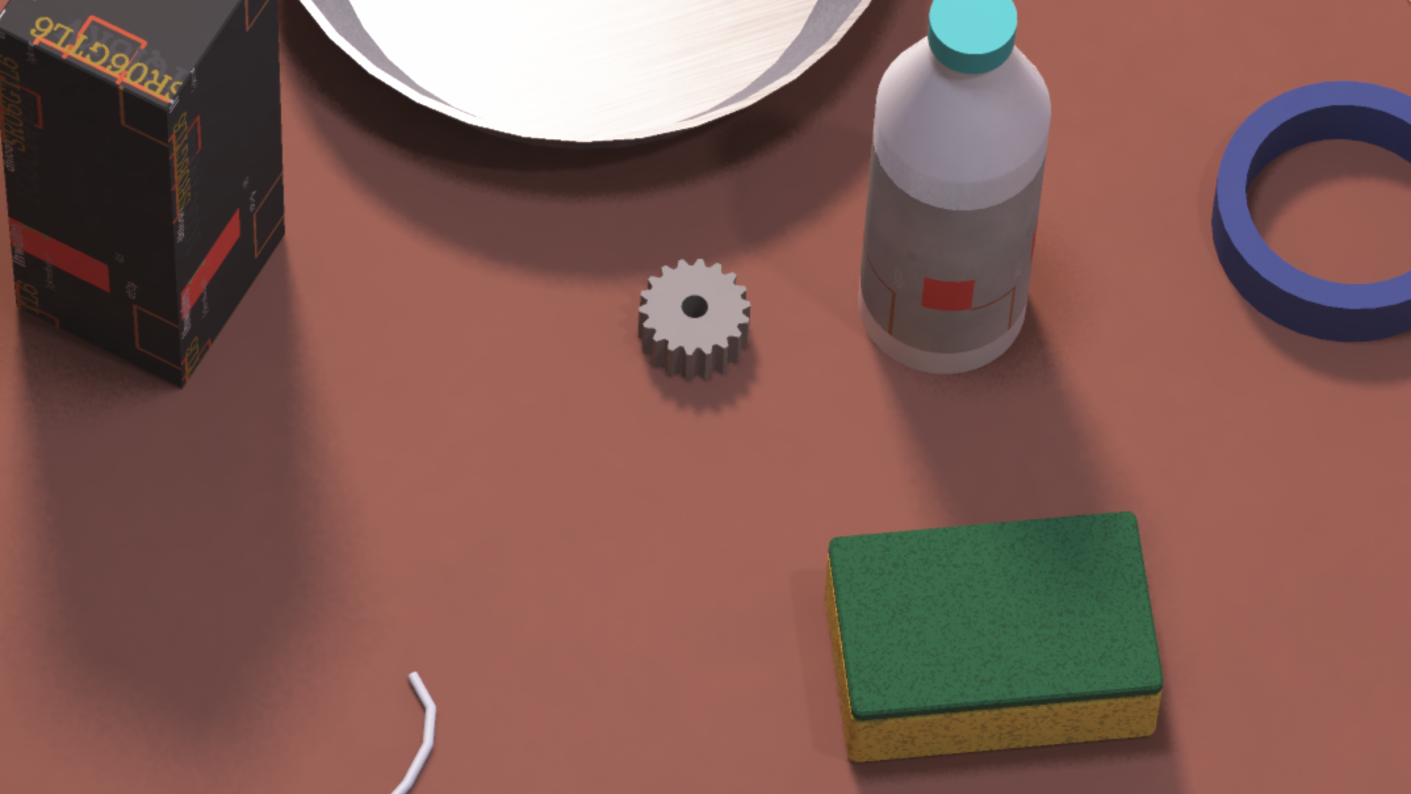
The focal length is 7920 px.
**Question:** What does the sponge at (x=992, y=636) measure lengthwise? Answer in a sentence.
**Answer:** It's 11 cm long.

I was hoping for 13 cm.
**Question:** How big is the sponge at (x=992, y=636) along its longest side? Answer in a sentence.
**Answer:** That's around 11 cm.

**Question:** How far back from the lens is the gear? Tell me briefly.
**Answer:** Approximately 285 cm.

